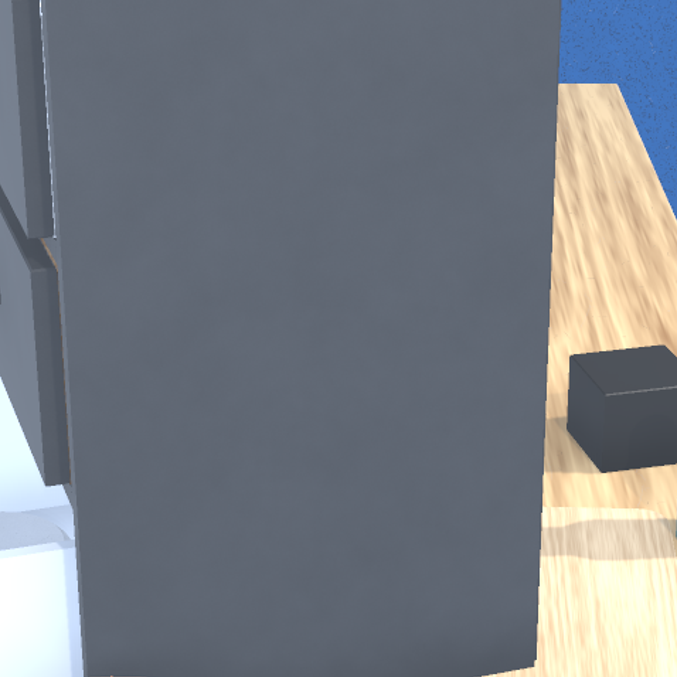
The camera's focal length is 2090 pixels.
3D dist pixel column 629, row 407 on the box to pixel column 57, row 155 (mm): 495
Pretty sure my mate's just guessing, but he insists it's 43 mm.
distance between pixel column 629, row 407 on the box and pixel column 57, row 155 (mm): 495
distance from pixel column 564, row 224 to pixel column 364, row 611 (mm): 716
